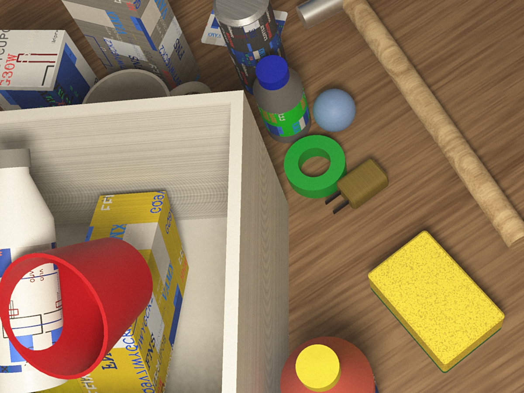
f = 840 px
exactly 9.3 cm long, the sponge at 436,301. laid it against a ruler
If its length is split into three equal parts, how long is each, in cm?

That would be 3.1 centimeters.

